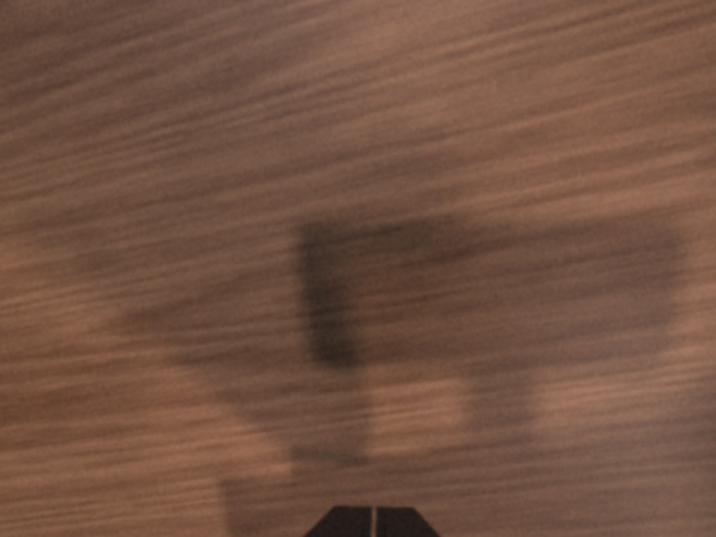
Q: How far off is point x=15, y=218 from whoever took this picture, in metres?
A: About 0.105 metres.
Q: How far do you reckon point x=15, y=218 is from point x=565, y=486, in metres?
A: About 0.128 metres.
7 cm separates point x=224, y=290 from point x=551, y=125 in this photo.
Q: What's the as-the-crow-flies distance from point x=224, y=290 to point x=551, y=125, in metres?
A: 0.07 metres.
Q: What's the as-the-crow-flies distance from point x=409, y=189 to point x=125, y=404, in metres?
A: About 0.082 metres.
